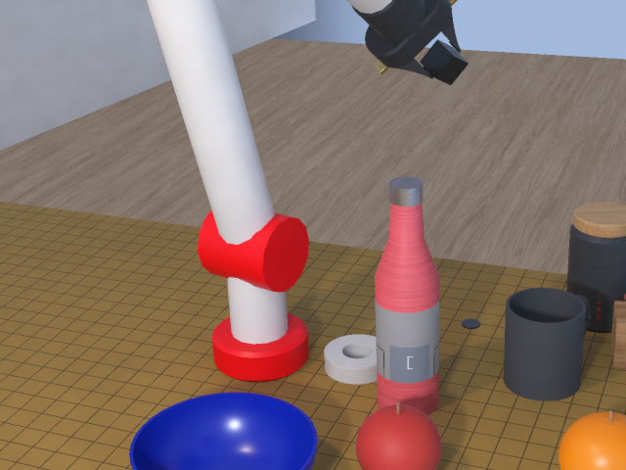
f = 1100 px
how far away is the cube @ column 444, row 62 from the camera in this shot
around 134.2 centimetres
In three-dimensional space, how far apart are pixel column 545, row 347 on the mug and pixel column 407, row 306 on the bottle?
around 14.8 centimetres
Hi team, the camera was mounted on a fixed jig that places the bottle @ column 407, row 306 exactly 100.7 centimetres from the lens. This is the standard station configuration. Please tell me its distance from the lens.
100.7 centimetres
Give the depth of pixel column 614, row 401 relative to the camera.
around 106.8 centimetres
